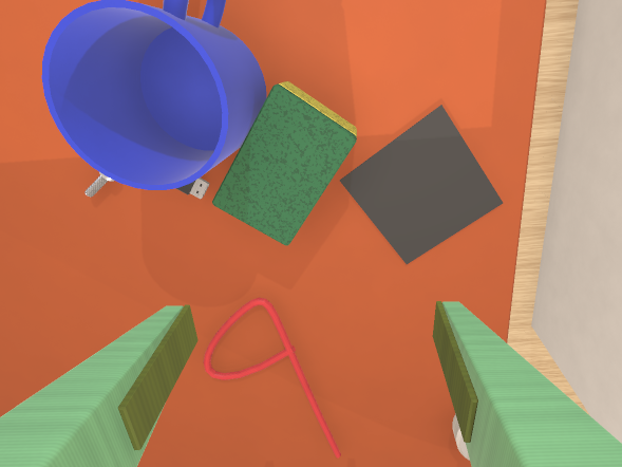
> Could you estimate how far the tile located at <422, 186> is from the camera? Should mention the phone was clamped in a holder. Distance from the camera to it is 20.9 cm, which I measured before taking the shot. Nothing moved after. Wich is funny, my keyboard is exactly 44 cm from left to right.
20.9 cm
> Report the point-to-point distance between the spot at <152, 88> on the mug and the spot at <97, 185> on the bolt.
about 6.4 cm
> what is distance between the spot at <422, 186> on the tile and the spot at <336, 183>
about 4.9 cm
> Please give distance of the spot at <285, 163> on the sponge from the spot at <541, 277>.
about 73.8 cm
